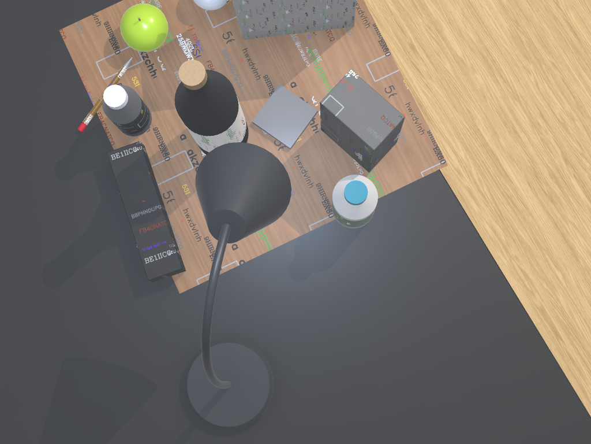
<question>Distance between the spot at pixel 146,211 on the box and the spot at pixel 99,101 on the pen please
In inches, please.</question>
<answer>7.2 inches</answer>
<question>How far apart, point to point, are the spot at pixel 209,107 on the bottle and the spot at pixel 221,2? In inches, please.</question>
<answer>10.8 inches</answer>
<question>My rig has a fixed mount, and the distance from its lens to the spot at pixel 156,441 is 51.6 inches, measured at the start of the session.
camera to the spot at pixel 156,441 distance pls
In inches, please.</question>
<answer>51.6 inches</answer>
